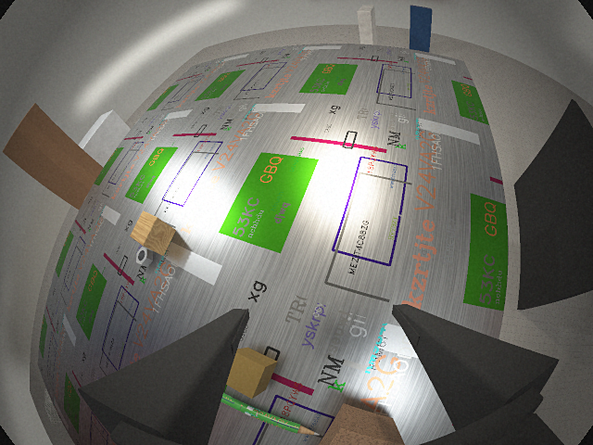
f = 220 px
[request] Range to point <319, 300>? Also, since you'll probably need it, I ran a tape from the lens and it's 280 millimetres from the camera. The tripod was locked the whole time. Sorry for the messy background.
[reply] 280 millimetres
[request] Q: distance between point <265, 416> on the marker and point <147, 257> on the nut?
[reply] 344 millimetres
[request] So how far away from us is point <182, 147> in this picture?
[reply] 511 millimetres
